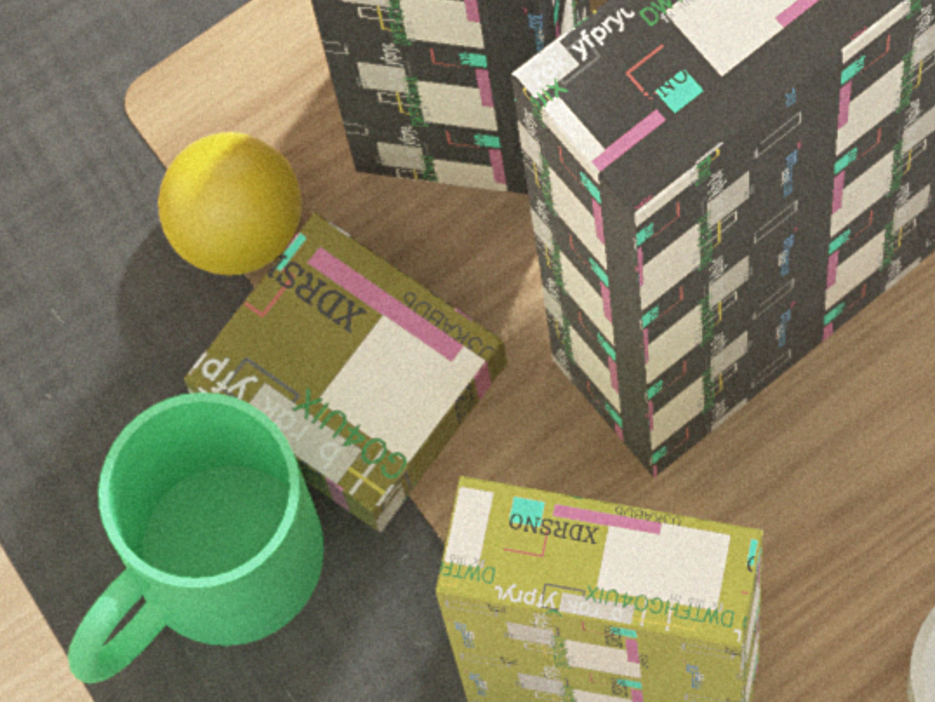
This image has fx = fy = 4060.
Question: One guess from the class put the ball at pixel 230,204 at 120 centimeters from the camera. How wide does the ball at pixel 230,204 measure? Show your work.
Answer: Depth ≈ 141.8 cm
Edge pixels: (159, 203), (301, 203)
Apparent size = 301 − 159 = 142 px
True size = depth × apparent size / focal length = 141.8 × 142 / 4060 = 5.0 cm
